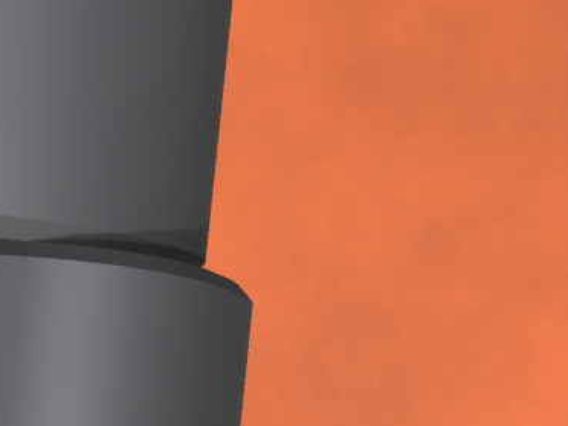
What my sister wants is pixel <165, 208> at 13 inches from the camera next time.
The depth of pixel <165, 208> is 16.6 inches.
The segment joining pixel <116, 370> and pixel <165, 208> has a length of 1.2 inches.
